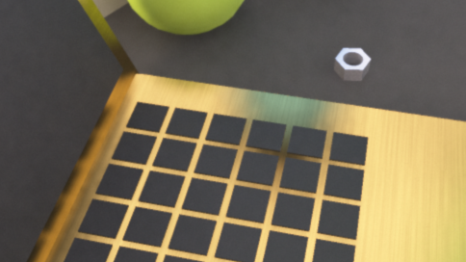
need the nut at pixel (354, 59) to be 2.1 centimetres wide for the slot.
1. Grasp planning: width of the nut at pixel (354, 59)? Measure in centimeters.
1.8 centimetres
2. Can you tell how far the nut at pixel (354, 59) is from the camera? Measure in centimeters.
32.8 centimetres
